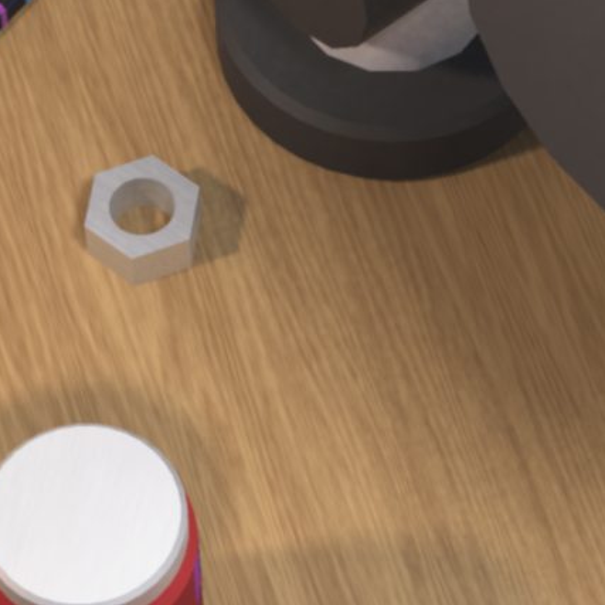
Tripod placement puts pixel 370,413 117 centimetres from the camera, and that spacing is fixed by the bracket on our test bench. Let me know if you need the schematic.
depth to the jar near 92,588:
100.4 centimetres
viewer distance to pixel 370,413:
117 centimetres
